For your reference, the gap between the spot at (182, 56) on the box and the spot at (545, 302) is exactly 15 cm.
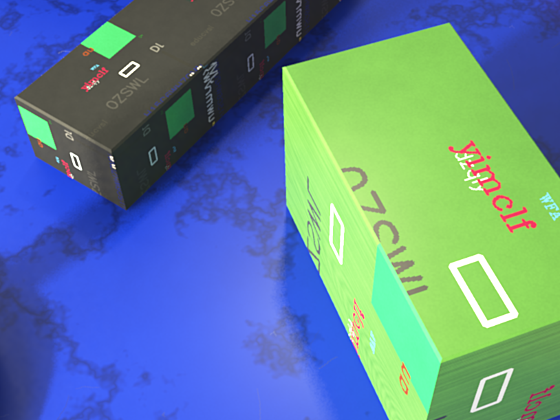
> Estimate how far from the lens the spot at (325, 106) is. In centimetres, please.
It's 24.1 cm away.
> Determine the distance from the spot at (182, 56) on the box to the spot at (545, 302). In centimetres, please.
15 cm
